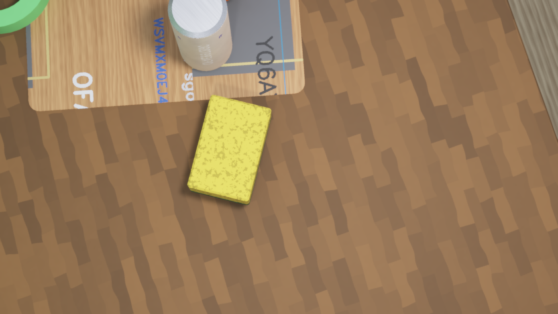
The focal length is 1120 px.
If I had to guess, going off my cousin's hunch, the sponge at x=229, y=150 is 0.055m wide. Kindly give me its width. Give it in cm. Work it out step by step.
Depth ≈ 107.7 cm
Endpoints: (198, 141), (260, 157)
Span in the image = √((260 − 198)² + (157 − 141)²) = 64 px
Real span = depth × span in the image / focal length = 107.7 × 64 / 1120 = 6.2 cm
